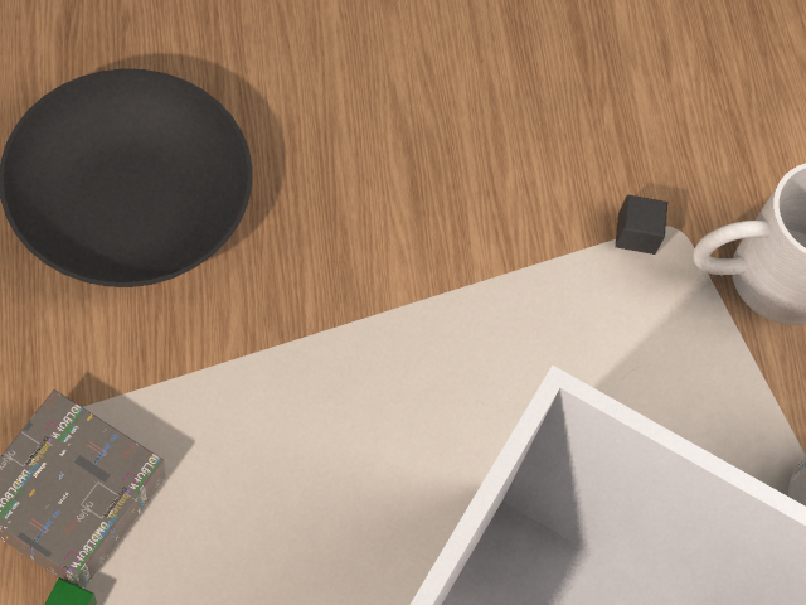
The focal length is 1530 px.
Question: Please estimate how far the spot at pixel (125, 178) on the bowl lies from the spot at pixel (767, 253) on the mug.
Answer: ~0.392 m.

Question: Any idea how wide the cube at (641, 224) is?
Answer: ~0.029 m.

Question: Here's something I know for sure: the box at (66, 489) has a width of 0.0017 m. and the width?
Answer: Roughly 0.081 m. The 0.0017 m figure must have the wrong number or unit.

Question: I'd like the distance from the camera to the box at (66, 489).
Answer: ~0.842 m.

